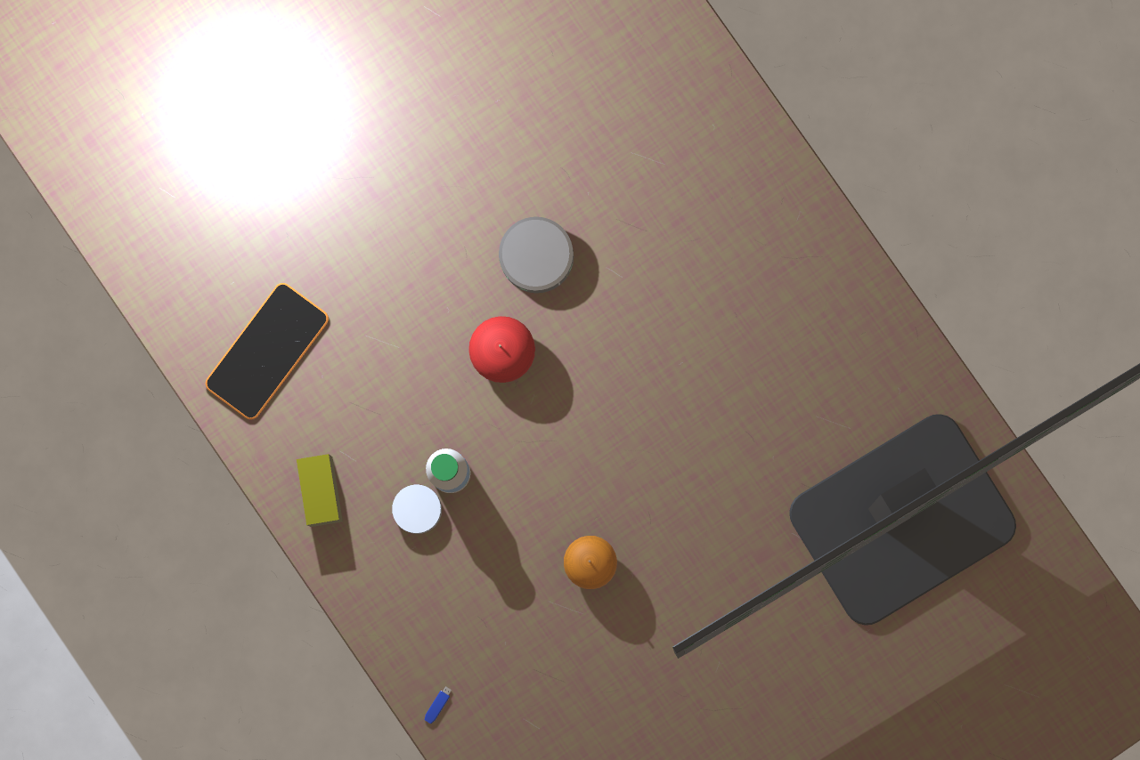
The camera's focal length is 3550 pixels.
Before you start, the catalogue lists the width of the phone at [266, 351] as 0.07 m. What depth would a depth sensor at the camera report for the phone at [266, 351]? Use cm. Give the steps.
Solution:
Actual size = 7.0 cm (given)
Edge pixels: (241, 332), (292, 370)
Apparent size = √((292 − 241)² + (370 − 332)²) = 64 px
Depth = focal length × actual size / apparent size = 3550 × 7.0 / 64 = 388.3 cm
